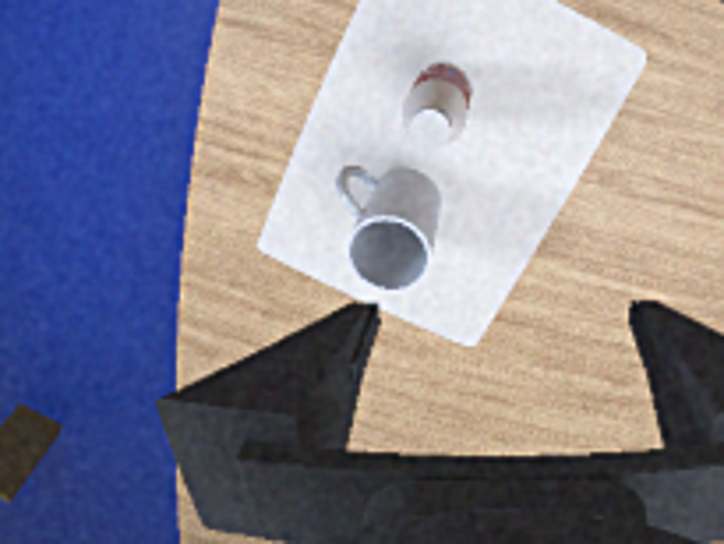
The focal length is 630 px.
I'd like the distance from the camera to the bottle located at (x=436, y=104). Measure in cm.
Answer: 44 centimeters
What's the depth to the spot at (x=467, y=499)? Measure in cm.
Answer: 10 centimeters
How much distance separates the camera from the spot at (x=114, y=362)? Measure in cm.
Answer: 195 centimeters
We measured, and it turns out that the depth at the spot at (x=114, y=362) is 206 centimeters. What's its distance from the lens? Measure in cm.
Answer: 206 centimeters
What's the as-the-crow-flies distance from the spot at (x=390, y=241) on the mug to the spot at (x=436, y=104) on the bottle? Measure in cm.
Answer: 20 centimeters
